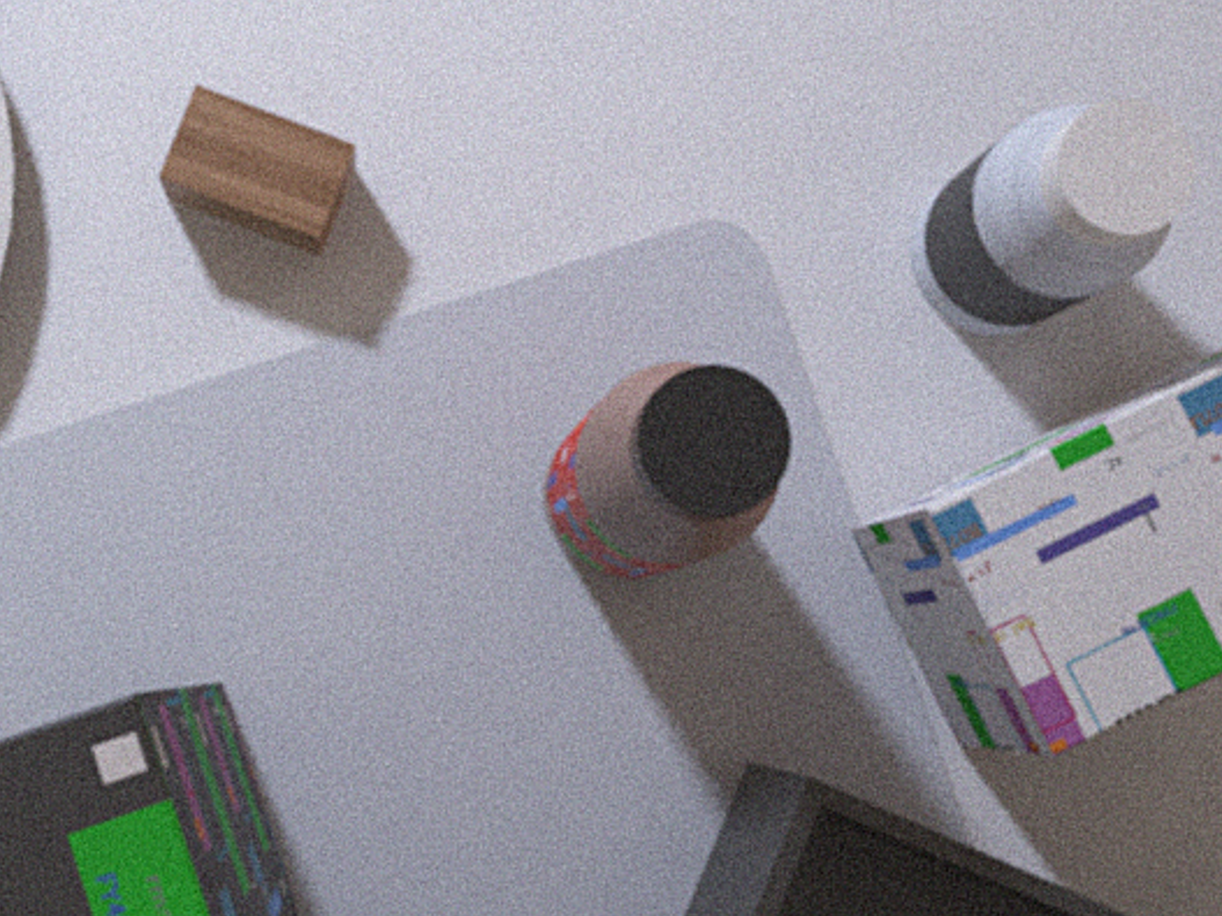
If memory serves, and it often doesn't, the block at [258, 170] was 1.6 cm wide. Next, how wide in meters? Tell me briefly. Around 0.029 m, I'd say.
